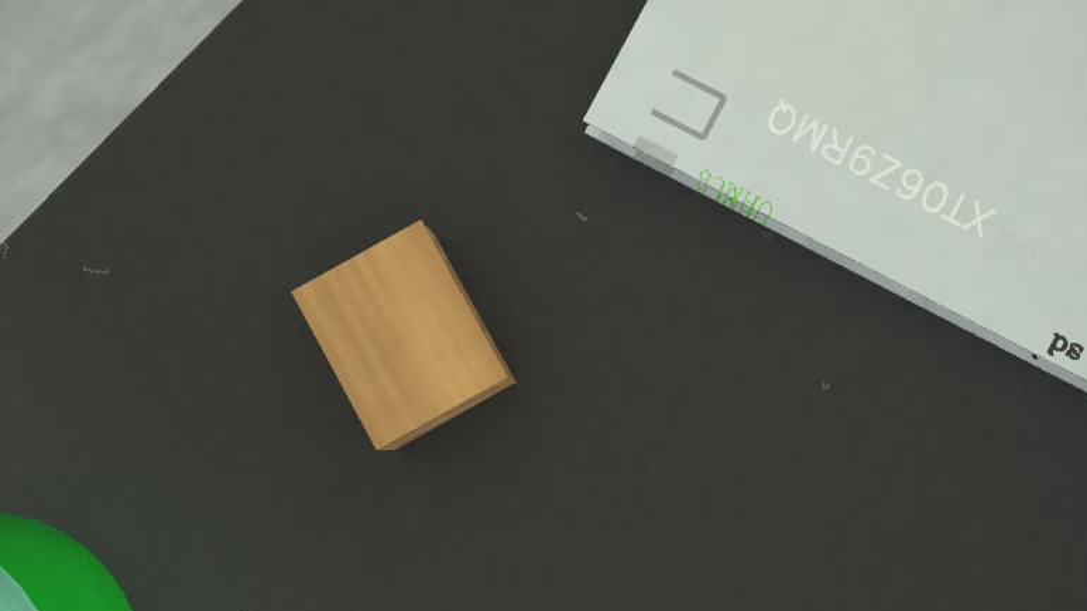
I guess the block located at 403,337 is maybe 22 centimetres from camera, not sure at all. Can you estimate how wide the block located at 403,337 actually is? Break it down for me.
Distance ≈ 26.7 cm
Opposite edges: (336, 374), (469, 300)
Apparent size = √((469 − 336)² + (374 − 300)²) = 152 px
Focal length ≈ 1270 px
Real size = distance × apparent size / focal length = 26.7 × 152 / 1270 = 3.2 cm
